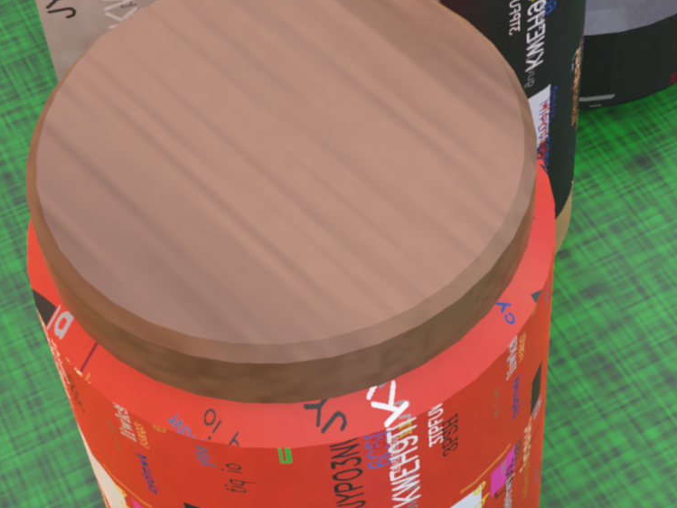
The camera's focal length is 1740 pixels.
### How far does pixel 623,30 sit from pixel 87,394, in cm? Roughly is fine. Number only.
19

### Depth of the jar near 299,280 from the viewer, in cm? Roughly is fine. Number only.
26

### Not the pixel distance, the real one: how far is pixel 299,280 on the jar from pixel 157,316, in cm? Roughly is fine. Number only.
2

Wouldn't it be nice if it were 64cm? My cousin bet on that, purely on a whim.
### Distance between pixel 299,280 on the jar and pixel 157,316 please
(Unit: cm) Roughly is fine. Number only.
2

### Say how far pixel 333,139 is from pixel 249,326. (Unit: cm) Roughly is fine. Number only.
4

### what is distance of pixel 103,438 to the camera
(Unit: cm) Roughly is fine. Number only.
29

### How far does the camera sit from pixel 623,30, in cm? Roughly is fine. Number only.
41

